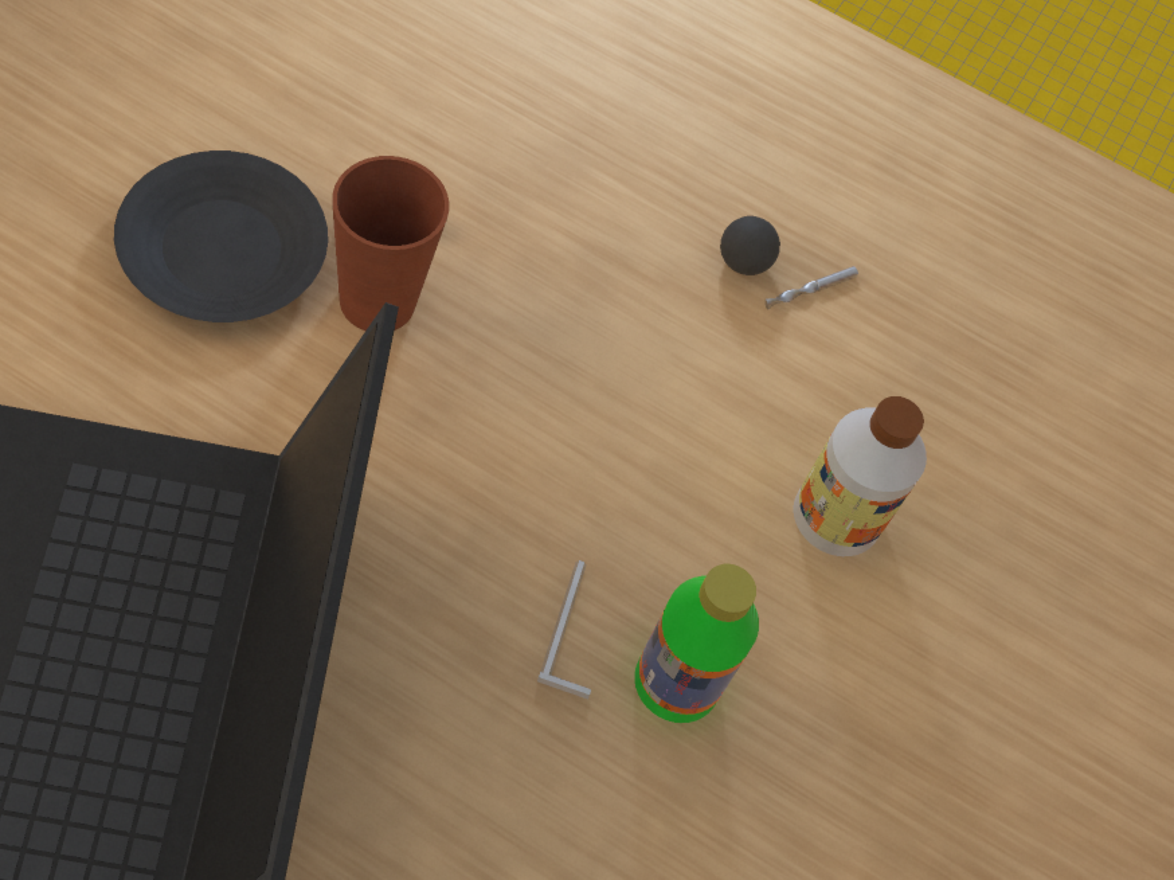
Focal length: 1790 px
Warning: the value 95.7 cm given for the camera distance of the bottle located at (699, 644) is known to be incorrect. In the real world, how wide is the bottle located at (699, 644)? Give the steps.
Depth ≈ 103.8 cm
Edge pixels: (659, 619), (740, 664)
Size in the image = √((740 − 659)² + (664 − 619)²) = 93 px
Physical size = depth × size in the image ÷ focal length = 103.8 × 93 ÷ 1790 = 5.4 cm
